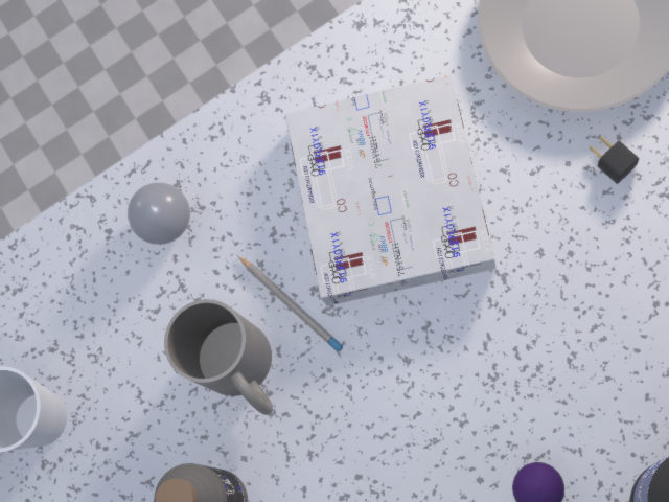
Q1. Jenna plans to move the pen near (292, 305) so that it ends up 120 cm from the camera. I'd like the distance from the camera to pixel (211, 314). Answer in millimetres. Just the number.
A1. 1009

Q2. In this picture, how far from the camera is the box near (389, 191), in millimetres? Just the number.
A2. 1027

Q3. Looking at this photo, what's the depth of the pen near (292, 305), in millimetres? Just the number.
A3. 1049

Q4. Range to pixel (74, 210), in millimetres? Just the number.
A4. 1112

